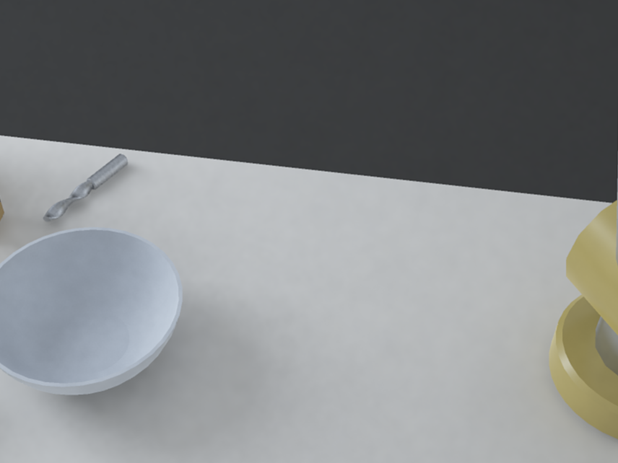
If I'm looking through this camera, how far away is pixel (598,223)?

It's about 66.8 cm away.

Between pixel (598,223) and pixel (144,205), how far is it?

About 40.8 cm apart.

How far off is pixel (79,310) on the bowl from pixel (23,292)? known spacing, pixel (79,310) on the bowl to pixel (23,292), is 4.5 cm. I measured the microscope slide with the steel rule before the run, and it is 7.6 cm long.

It's 4.5 cm, as stated.

